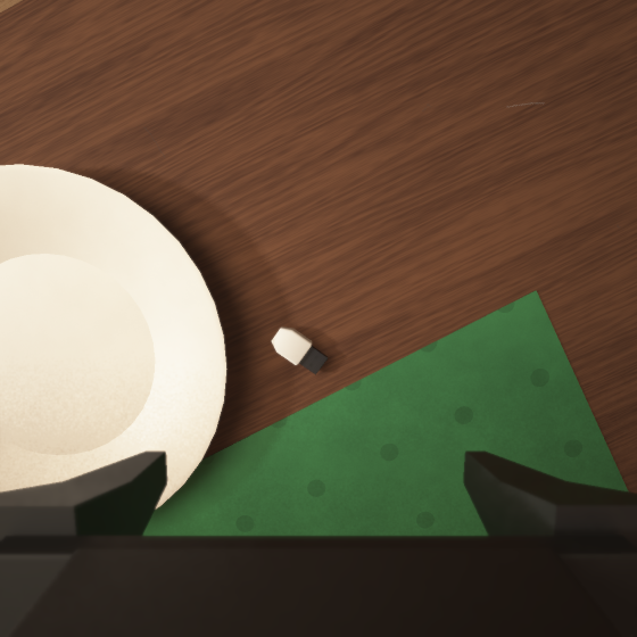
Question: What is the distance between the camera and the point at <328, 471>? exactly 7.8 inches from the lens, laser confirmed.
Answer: 7.8 inches

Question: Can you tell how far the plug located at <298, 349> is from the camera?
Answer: about 7.3 inches

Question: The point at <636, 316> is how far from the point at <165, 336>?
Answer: about 7.8 inches

